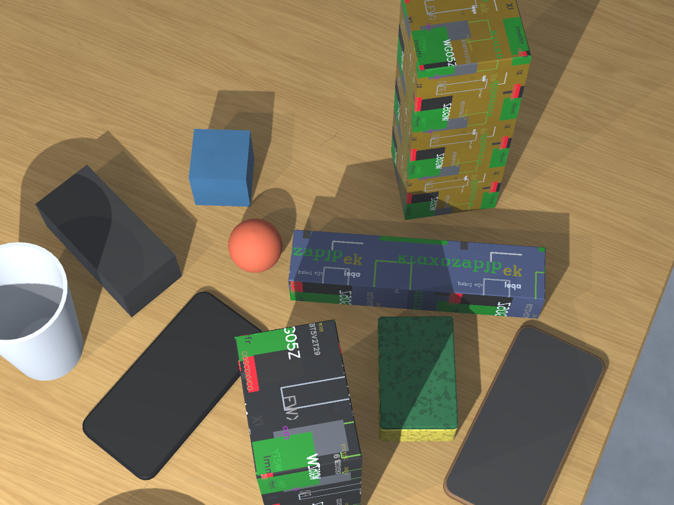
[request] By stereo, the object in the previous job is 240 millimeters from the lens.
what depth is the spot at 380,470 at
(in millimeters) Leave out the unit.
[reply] 863
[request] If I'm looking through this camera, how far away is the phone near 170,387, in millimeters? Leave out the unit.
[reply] 883
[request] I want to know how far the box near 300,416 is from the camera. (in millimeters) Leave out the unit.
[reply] 715
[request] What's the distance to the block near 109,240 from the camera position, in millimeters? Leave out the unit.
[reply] 902
